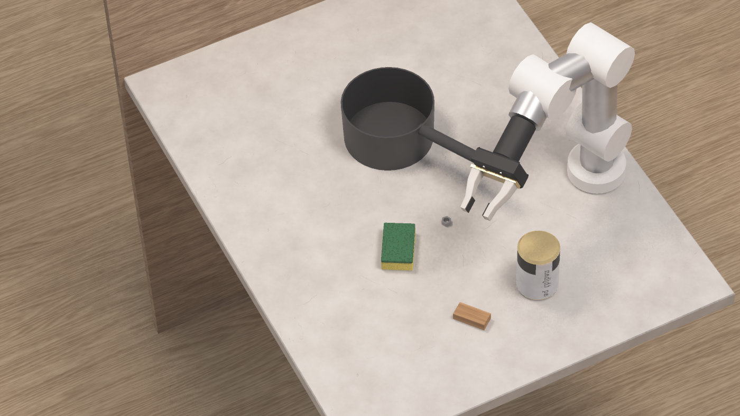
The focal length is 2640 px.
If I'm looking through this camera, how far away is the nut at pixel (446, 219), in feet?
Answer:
15.5
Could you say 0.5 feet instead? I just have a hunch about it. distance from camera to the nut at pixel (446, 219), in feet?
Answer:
15.5
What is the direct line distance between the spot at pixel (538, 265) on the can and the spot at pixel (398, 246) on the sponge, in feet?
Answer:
0.9
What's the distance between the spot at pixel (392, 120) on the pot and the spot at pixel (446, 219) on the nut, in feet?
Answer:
0.8
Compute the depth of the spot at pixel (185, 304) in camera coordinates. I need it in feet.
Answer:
18.2
